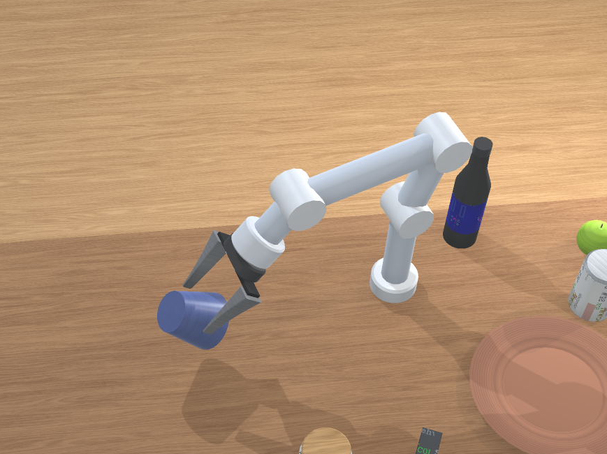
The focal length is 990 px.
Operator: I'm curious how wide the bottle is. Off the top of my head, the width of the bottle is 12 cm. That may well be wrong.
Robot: 6 cm
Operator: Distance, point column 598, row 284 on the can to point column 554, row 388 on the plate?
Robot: 18 cm
